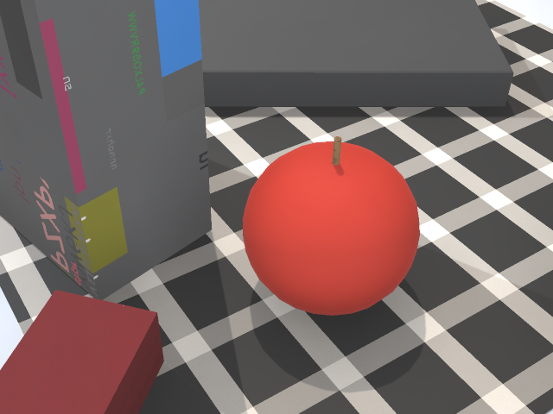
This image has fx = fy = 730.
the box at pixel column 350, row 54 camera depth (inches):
15
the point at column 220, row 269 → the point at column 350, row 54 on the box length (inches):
6
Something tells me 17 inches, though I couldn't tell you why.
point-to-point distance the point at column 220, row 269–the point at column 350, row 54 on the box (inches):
6
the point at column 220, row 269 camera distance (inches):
11.4
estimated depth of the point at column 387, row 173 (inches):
9.8
